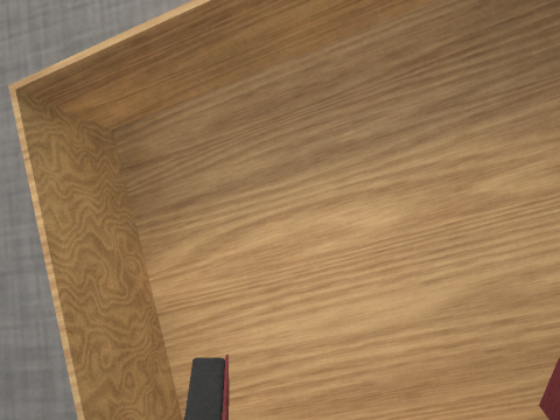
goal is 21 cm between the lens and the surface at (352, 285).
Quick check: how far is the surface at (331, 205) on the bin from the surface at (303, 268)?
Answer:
Approximately 3.6 cm
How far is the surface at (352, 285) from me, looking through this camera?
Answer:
Approximately 22.8 cm
